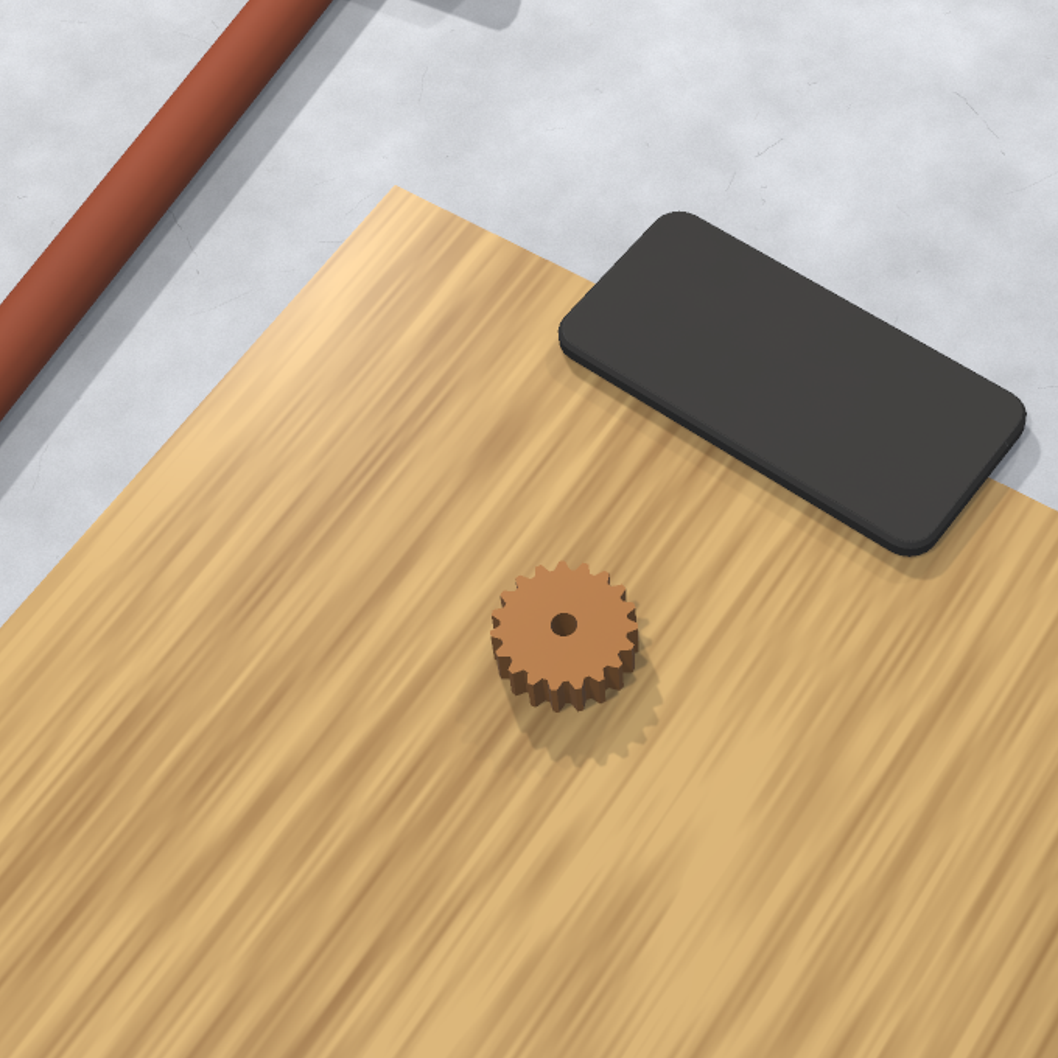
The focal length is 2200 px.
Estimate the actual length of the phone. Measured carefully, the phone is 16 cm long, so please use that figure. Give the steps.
Actual size = 16.0 cm (from the question)
No estimate is needed, so the answer is 16.0 cm.
